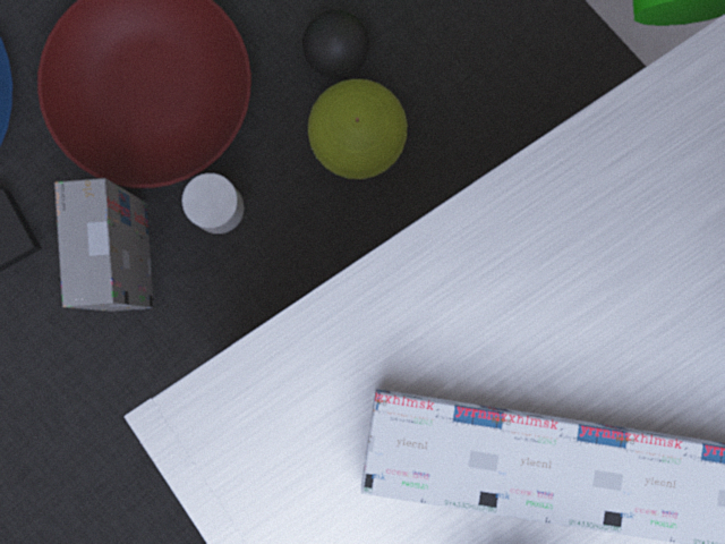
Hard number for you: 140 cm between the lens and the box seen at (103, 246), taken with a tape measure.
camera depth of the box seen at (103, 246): 140 cm
